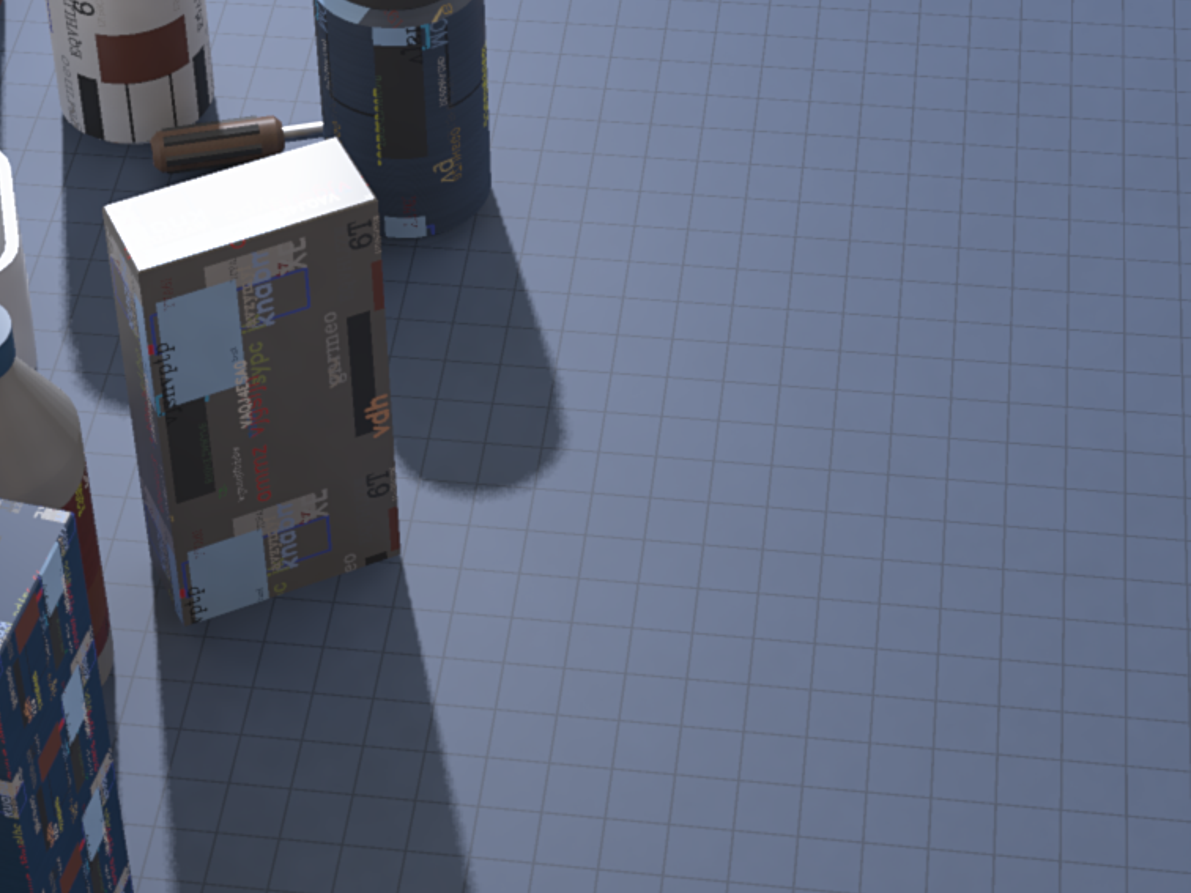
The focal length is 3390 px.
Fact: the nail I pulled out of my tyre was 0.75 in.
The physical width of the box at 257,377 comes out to 4 in.
